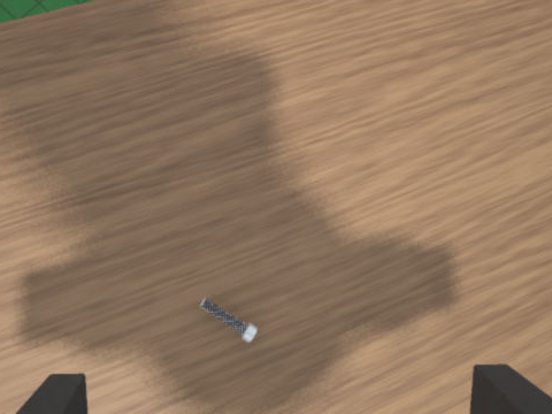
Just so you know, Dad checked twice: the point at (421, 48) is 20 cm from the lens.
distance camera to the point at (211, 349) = 16 cm
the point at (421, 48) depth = 20 cm
